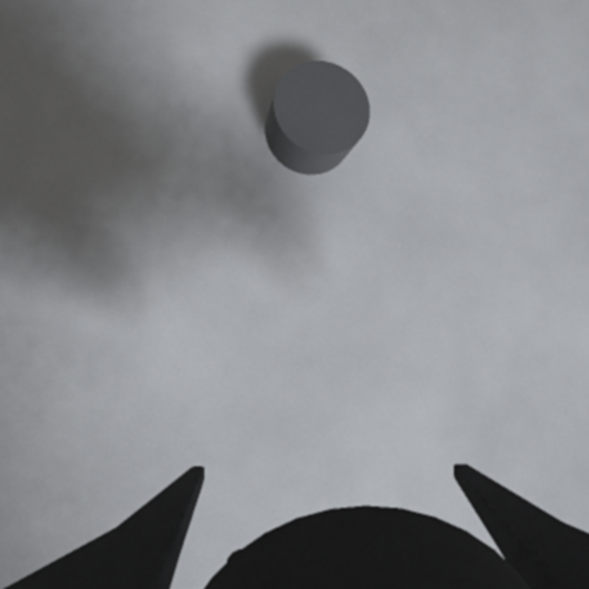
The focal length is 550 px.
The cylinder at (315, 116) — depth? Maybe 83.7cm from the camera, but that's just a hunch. 20.9cm
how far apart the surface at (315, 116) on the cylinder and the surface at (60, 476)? 16.5cm
